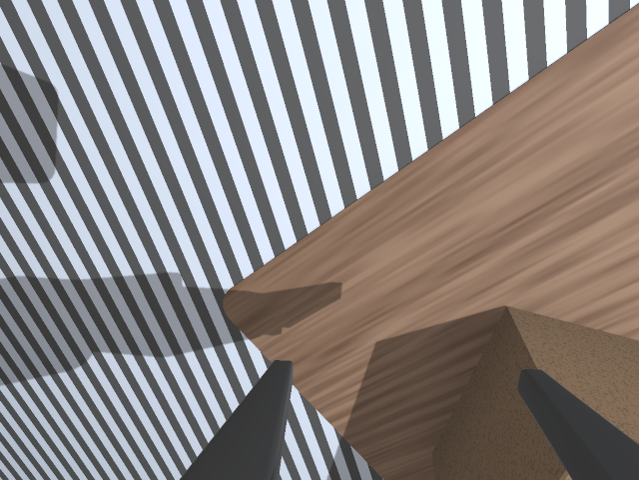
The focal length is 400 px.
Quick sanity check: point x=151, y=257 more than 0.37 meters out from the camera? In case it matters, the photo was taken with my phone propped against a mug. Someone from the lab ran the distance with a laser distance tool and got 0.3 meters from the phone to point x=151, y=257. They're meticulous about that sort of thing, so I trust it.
no
